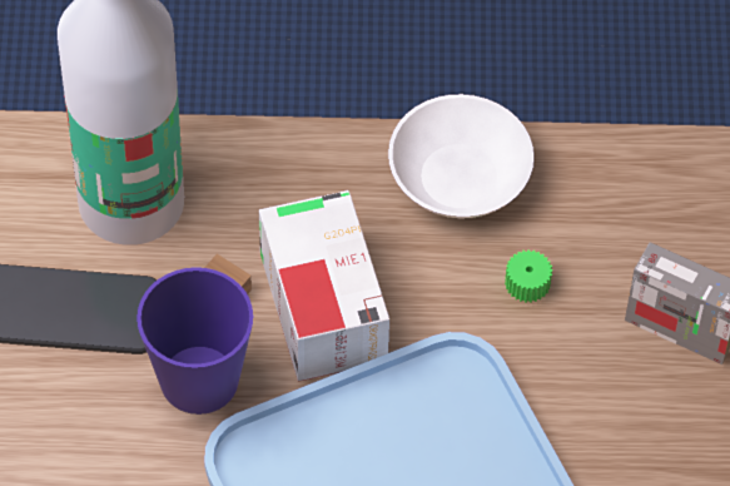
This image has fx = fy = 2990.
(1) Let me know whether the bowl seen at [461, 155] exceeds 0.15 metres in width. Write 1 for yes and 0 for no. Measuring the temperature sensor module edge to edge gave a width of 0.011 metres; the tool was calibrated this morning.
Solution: 0
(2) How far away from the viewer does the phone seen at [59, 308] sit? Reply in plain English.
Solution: Measured from the camera, the phone seen at [59, 308] is 2.42 metres away.
